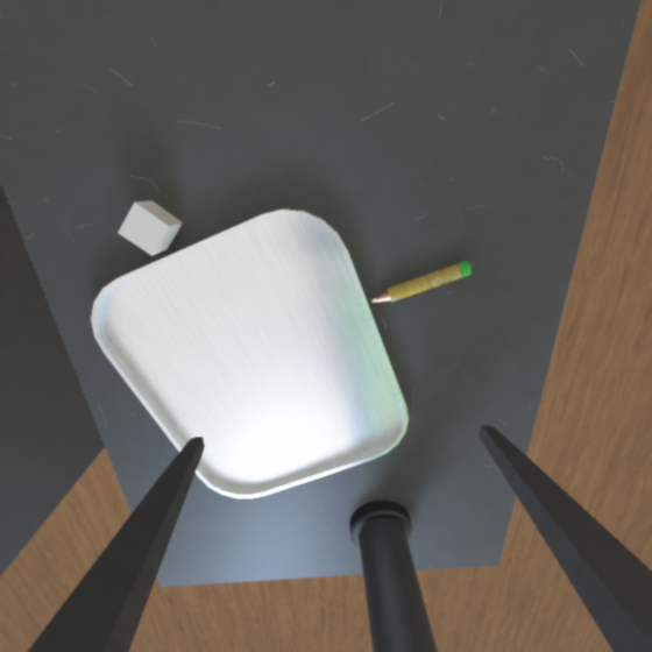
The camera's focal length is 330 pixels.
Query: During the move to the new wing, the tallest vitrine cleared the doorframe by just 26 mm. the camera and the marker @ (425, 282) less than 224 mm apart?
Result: No
